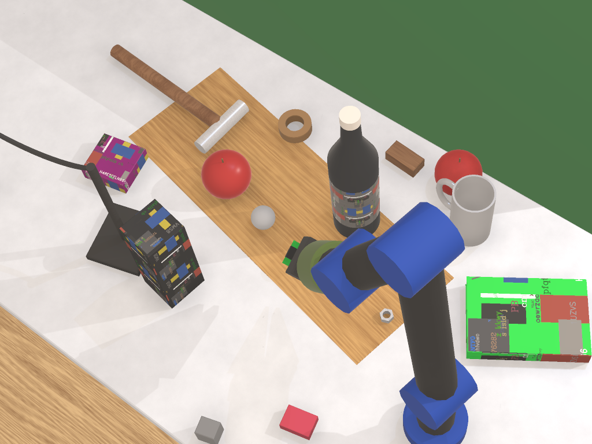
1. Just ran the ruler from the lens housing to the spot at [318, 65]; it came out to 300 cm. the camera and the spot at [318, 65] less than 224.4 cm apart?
No.
